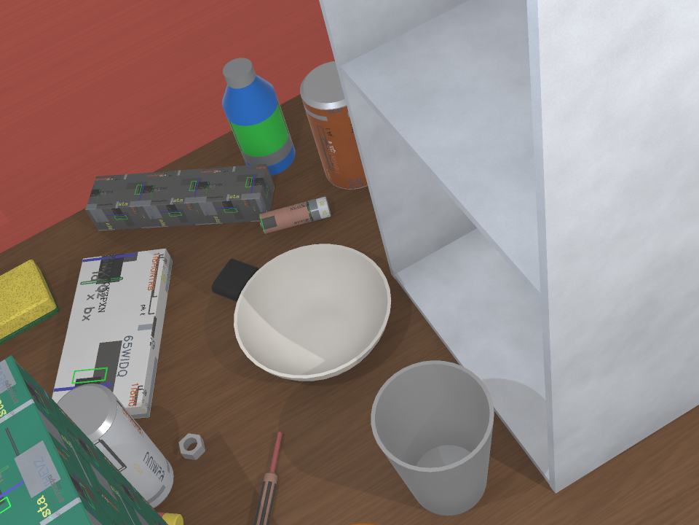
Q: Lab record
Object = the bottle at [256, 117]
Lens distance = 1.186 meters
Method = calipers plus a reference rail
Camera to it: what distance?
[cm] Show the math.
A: Depth ≈ 118.6 cm (your figure)
Answer: 118.6 cm
